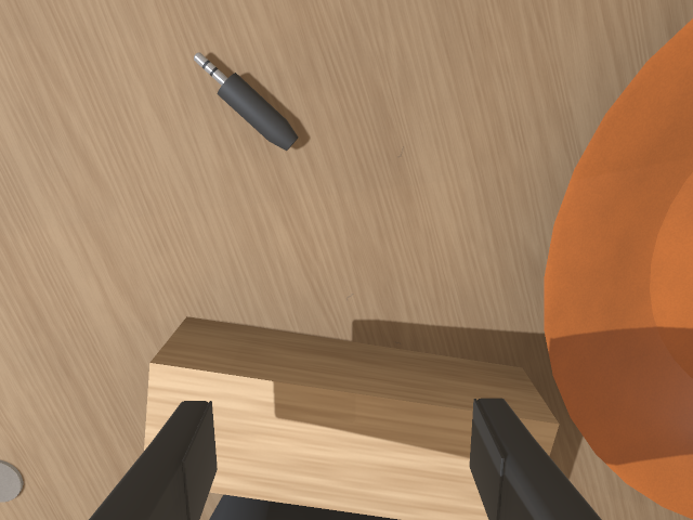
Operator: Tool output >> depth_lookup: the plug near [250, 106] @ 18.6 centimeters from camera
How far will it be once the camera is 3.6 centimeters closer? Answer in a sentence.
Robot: That would be 15 centimeters.
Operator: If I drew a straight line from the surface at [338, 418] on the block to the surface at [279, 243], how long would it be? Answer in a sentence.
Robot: The segment joining the surface at [338, 418] on the block and the surface at [279, 243] has a length of 7.1 centimeters.
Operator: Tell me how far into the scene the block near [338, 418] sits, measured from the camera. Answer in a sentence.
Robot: The depth of the block near [338, 418] is 18.4 centimeters.
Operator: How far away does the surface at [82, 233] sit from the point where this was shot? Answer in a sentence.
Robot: The range from the camera to the surface at [82, 233] is 21 centimeters.
